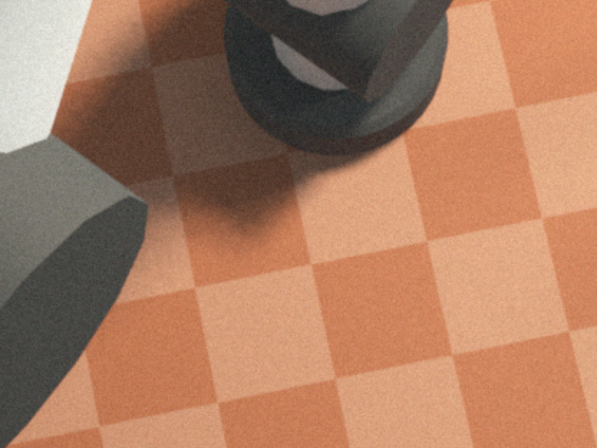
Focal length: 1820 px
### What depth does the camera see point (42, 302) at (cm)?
roughly 34.3 cm

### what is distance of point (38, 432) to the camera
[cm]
roughly 82.8 cm

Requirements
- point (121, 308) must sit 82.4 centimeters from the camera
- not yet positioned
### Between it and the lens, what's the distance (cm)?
roughly 84.3 cm

